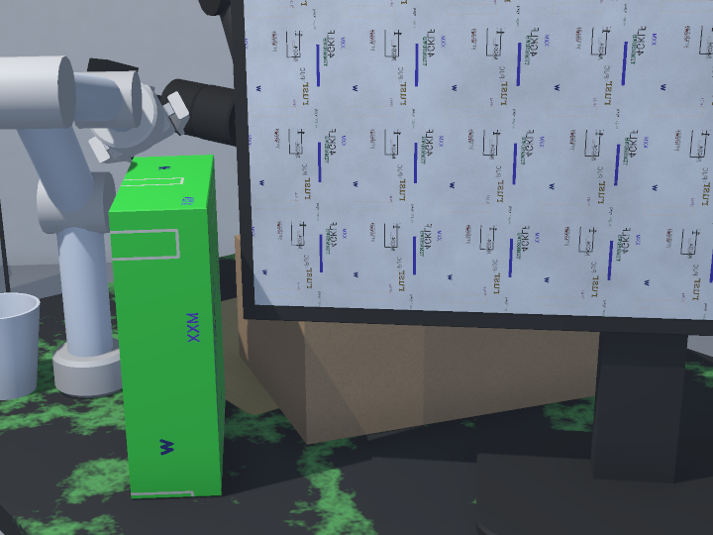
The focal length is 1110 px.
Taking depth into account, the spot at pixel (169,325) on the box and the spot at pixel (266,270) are 79 mm apart.
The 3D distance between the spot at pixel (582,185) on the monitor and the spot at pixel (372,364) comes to 235 mm.
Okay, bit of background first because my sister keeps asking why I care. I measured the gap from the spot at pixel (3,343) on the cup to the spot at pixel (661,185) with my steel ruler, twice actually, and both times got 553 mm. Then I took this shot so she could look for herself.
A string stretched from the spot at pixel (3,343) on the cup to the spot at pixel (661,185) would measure 553 mm.
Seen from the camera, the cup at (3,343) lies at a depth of 936 mm.
